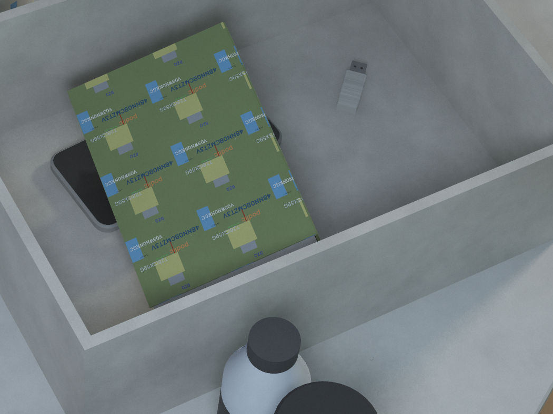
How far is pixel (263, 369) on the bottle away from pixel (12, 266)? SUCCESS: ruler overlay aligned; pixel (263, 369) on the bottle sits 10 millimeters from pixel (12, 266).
Roughly 200 millimeters. The 10 millimeters figure must have the wrong number or unit.
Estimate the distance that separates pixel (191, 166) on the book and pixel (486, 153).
approx. 253 millimeters
